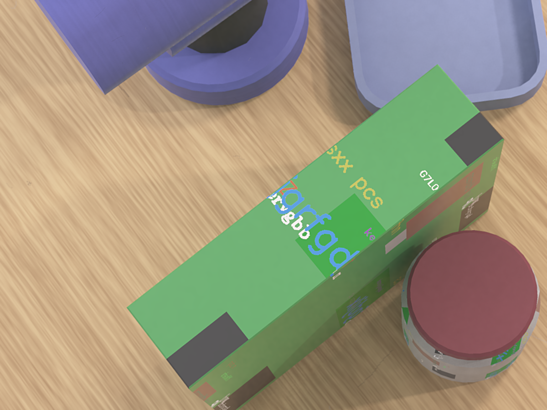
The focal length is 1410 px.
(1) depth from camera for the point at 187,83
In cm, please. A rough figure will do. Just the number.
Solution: 92
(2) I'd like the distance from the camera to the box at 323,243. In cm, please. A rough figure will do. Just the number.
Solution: 75
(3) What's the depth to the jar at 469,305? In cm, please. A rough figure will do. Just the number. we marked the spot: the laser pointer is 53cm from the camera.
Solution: 80
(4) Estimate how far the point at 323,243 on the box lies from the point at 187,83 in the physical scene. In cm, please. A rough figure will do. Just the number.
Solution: 21
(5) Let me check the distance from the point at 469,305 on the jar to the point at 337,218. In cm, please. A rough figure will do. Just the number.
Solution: 10
